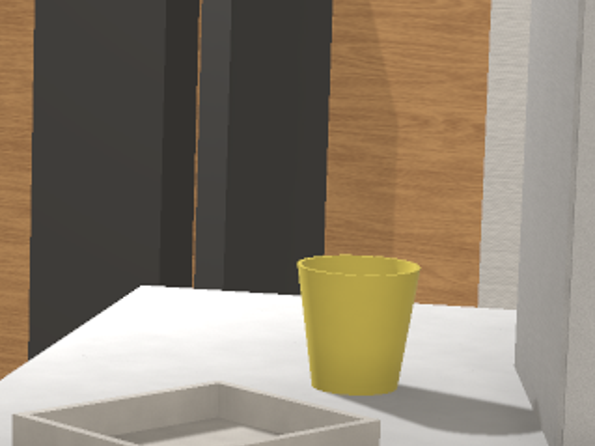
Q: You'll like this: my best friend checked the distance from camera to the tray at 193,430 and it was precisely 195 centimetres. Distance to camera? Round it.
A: 195 centimetres.
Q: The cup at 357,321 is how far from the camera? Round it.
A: 208 centimetres.
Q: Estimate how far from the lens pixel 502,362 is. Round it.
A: 223 centimetres.
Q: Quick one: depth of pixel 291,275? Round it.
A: 467 centimetres.
